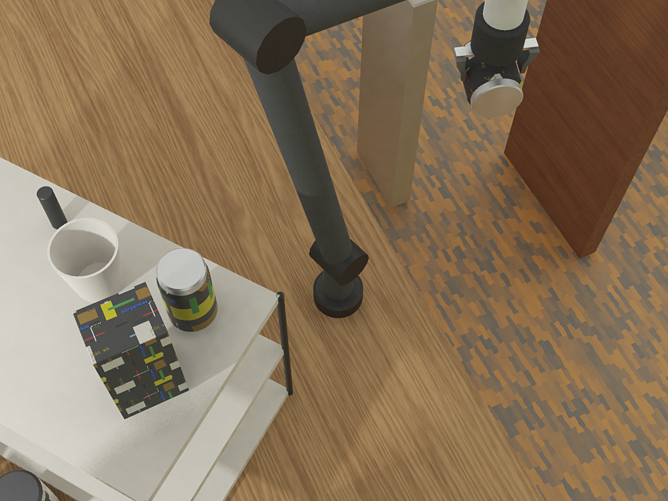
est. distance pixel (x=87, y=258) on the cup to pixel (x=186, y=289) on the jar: 19.5 cm
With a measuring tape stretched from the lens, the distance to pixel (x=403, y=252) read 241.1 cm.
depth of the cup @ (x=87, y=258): 108.2 cm
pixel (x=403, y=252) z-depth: 241.1 cm
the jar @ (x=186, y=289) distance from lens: 96.5 cm
